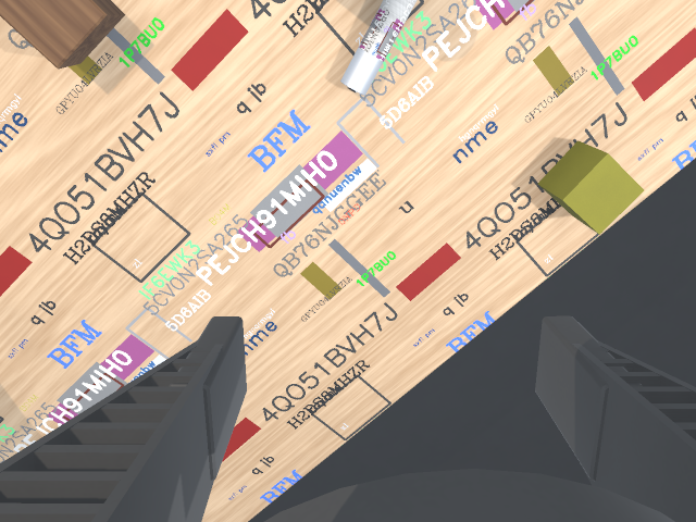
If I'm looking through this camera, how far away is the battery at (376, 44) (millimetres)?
345

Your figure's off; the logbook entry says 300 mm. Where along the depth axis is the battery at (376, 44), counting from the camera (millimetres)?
300

